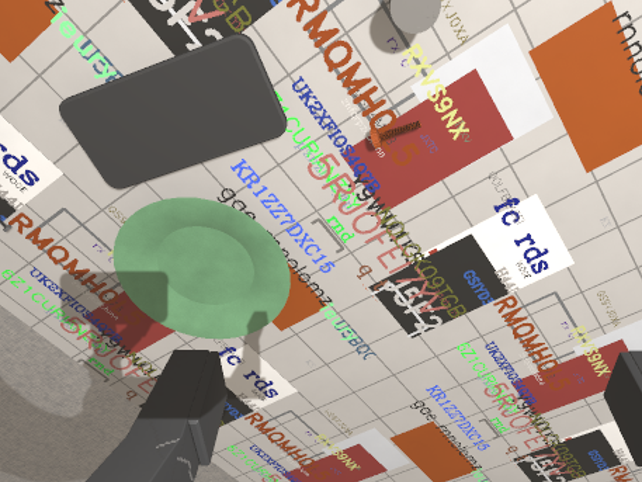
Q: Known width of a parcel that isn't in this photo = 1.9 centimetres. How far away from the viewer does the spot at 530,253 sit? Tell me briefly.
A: Looks like 46.3 centimetres.
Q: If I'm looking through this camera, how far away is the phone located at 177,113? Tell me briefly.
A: 41.4 centimetres or so.
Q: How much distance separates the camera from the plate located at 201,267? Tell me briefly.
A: Estimated at 49.5 centimetres.
